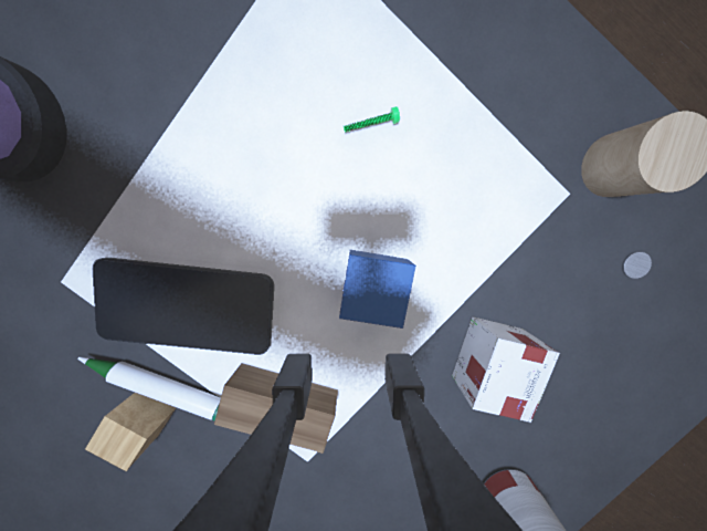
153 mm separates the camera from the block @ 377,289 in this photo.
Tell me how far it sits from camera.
153 mm.
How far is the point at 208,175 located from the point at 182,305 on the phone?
86 mm.
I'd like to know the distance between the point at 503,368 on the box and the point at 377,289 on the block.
85 mm.
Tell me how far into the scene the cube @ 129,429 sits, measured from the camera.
167 mm.
